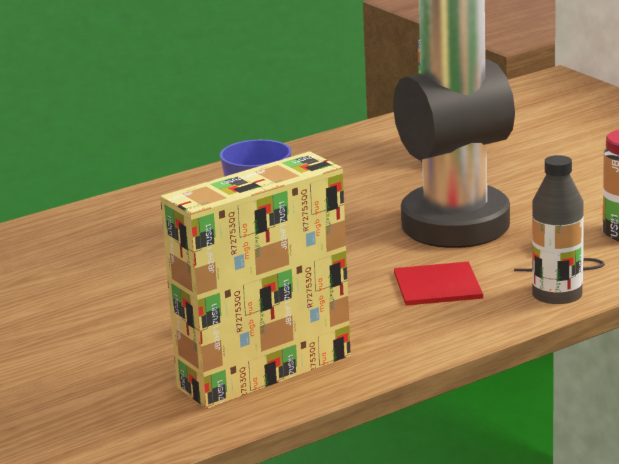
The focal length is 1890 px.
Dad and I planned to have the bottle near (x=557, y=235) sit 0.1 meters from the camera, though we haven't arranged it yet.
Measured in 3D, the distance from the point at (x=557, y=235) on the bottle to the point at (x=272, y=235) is 0.4 meters.
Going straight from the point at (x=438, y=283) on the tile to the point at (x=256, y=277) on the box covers 0.3 meters.
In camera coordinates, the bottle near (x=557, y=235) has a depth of 2.1 meters.
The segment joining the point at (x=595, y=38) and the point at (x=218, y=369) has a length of 1.1 meters.
